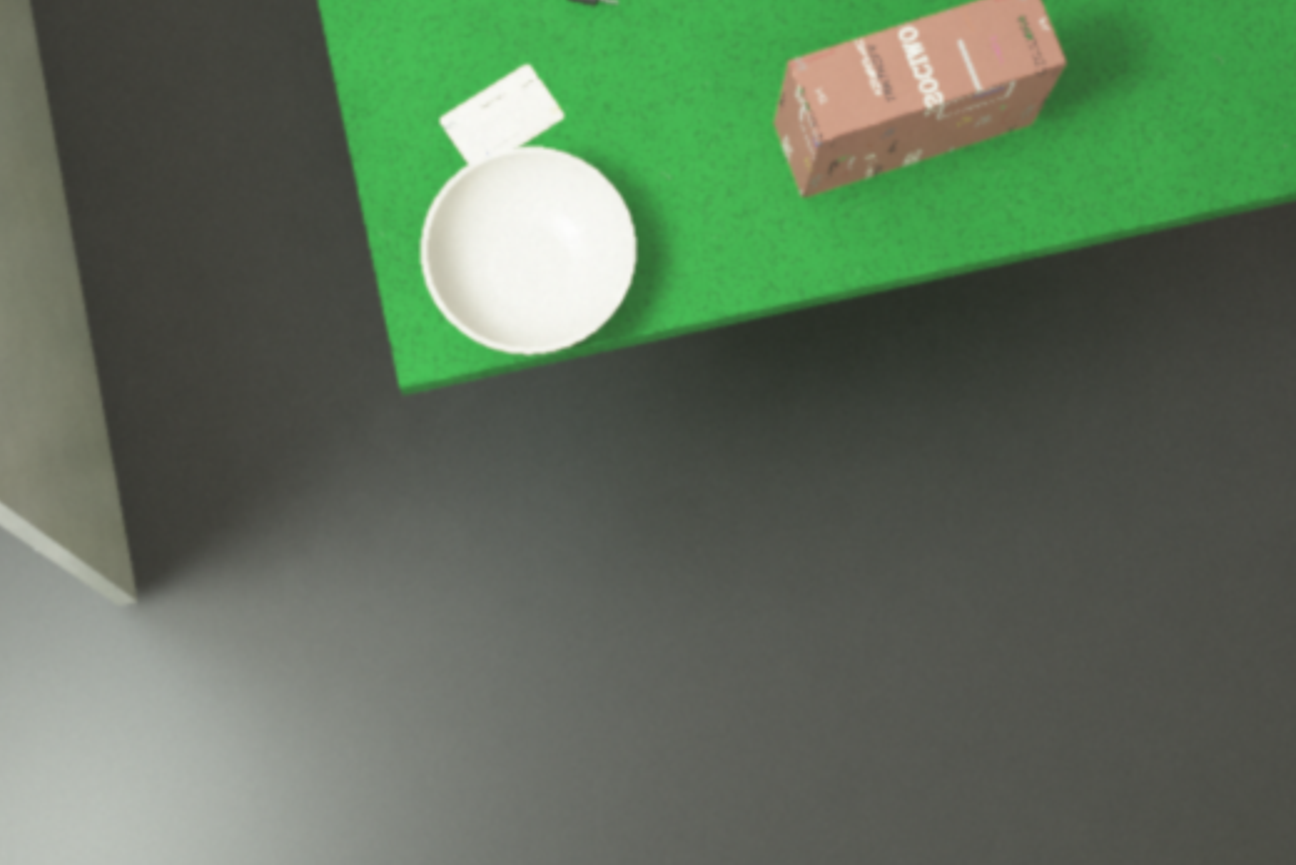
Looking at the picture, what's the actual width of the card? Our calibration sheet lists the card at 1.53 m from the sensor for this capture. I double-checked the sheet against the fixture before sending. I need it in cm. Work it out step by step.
Depth = 153.0 cm (given)
Edges: (486, 93), (518, 144)
Apparent span = sqrt((518 - 486)**2 + (144 - 93)**2) = 60 px
Focal length ~ 2340 px
Real span = depth * apparent span / focal length = 153.0 * 60 / 2340 = 3.9 cm
